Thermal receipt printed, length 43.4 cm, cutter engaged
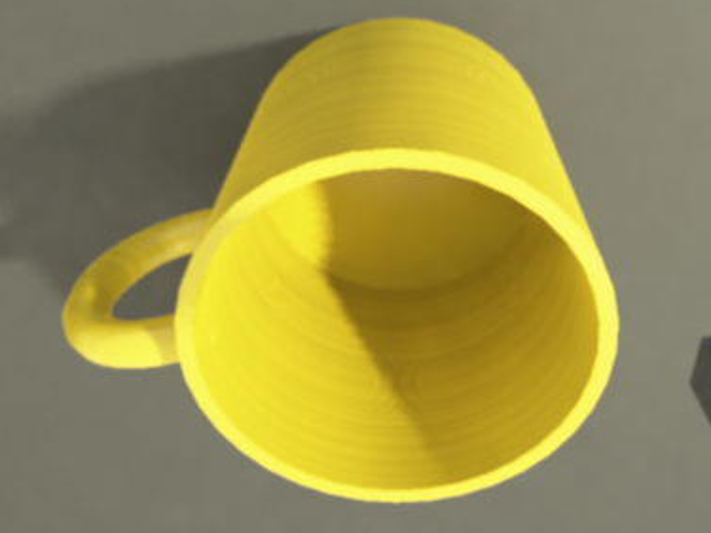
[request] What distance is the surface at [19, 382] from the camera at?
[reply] approximately 26.2 cm
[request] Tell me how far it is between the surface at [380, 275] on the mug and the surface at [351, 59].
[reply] approximately 7.7 cm
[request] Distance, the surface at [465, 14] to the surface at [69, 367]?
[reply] approximately 16.8 cm
